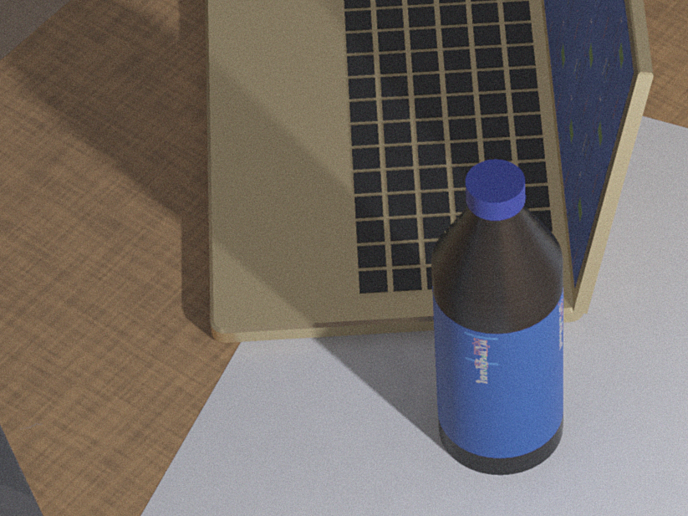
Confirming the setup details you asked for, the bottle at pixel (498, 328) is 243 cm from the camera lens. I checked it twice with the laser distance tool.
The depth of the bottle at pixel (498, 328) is 243 cm.
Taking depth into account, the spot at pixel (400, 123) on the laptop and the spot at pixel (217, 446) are 33 cm apart.
